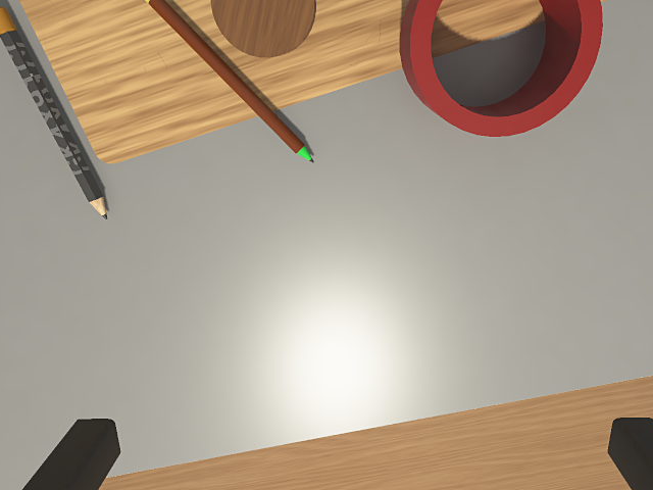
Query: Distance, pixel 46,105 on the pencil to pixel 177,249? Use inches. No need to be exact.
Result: ~5 inches
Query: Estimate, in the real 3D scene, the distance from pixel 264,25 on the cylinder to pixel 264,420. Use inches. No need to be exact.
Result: ~11 inches
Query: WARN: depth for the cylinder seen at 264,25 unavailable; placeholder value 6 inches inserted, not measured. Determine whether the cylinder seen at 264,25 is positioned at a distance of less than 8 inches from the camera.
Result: No
